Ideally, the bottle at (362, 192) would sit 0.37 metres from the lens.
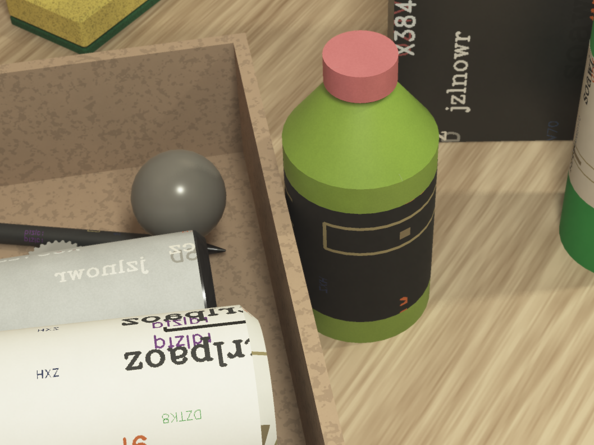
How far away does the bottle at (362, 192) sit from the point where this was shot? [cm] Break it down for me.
Physical span: about 6.4 cm
Edges: (284, 186), (435, 186)
Span in pixels = 435 - 284 = 151 px
Focal length: about 1220 px
Distance = focal length * physical span / span in pixels = 1220 * 6.4 / 151 = 51.7 cm
